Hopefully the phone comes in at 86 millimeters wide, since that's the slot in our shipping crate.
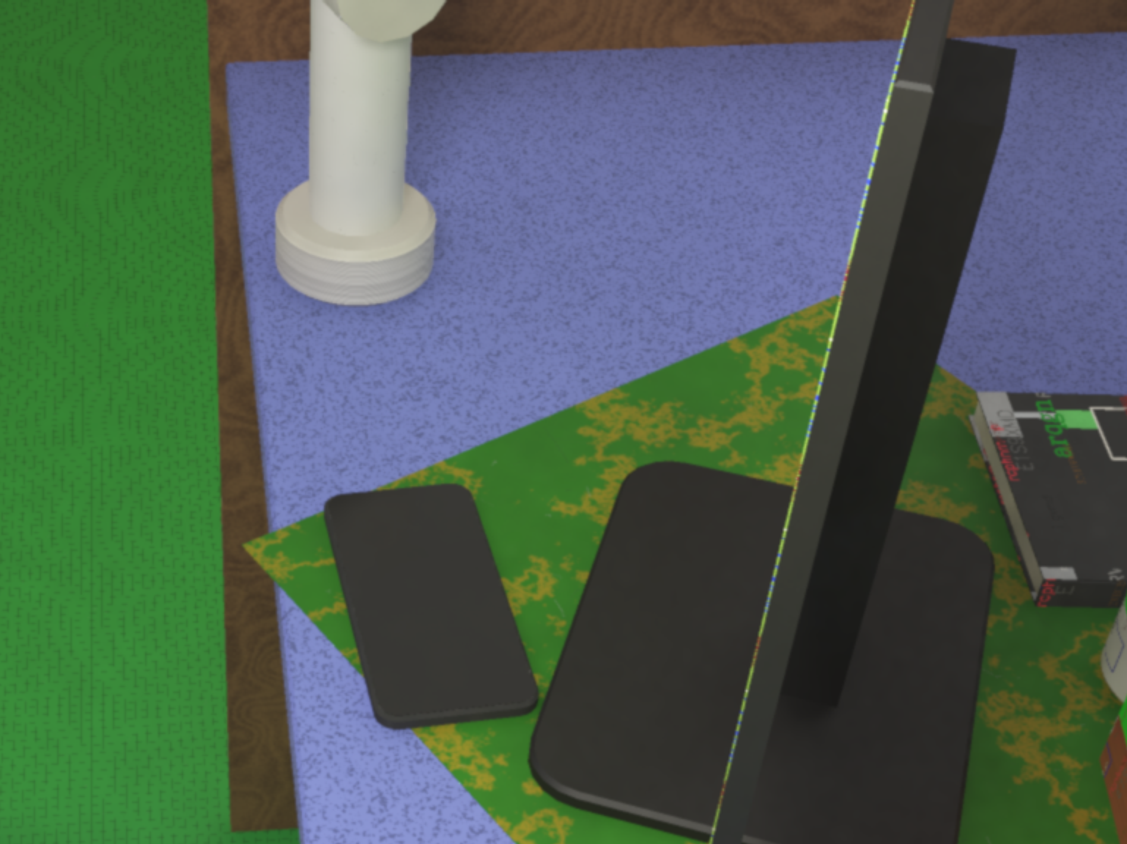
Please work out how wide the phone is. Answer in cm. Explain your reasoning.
Depth ≈ 85.1 cm
Edge pixels: (350, 625), (502, 586)
Span in the image = sqrt((502 - 350)^2 + (625 - 586)^2) = 157 px
Focal length ≈ 1950 px
Actual span = depth * span in the image / focal length = 85.1 * 157 / 1950 = 6.9 cm
